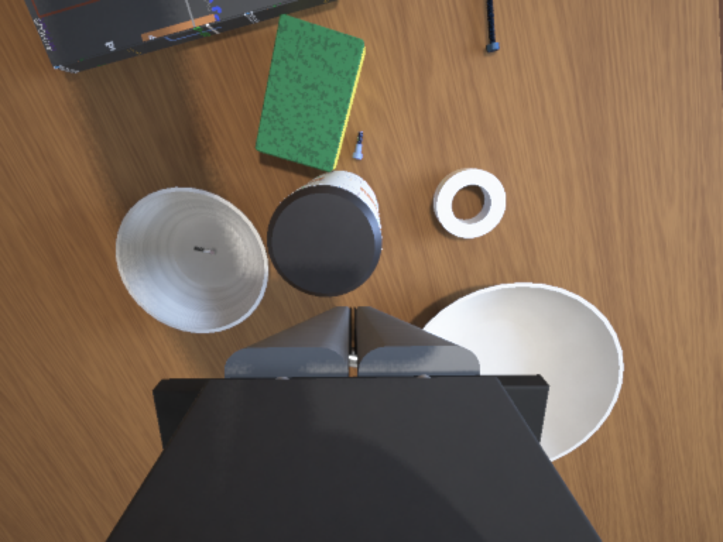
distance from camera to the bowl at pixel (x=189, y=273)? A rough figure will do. 35 centimetres or so.
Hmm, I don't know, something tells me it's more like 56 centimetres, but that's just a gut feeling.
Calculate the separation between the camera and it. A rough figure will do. That's 35 centimetres.
